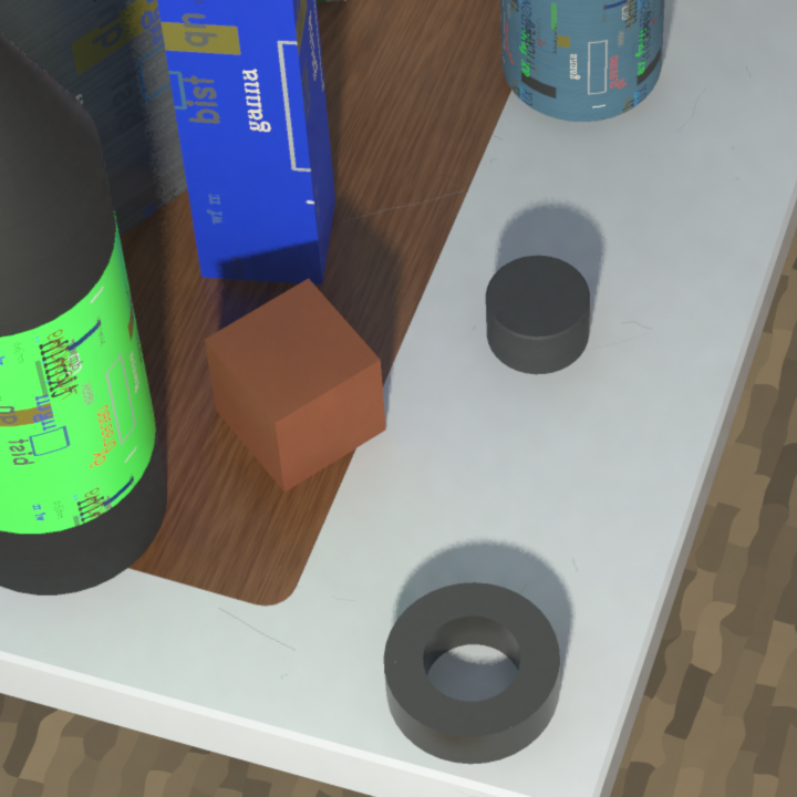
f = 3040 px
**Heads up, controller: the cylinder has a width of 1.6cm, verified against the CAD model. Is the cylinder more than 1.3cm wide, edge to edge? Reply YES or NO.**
YES.

